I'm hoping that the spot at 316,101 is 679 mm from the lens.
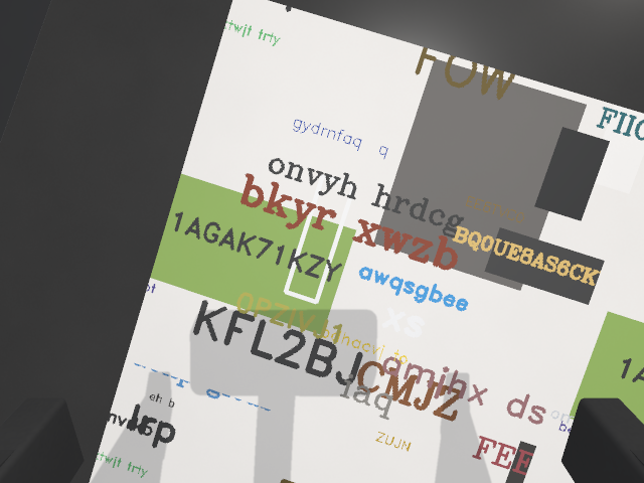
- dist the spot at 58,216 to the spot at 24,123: 41 mm.
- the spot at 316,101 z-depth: 155 mm.
